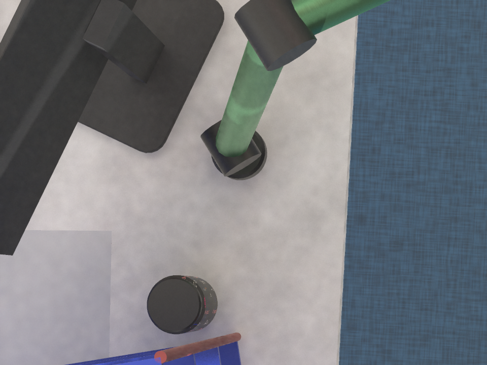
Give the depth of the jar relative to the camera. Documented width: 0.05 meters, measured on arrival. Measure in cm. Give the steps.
Real size ≈ 5.0 cm (as stated)
Endpoints: (182, 275), (182, 333)
Apparent size = 333 − 275 = 58 px
Focal length ≈ 1420 px
Depth = focal length × real size / apparent size = 1420 × 5.0 / 58 = 122.4 cm
